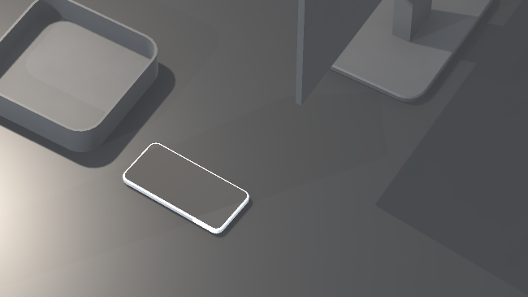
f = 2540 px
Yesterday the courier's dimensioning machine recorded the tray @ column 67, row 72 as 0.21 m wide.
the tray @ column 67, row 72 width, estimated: 0.21 m
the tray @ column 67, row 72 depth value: 3.51 m
